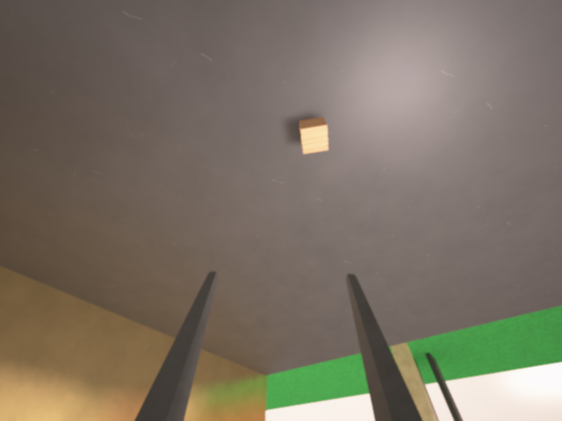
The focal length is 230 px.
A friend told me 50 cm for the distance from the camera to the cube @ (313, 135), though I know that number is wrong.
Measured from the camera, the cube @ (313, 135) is 29 cm away.
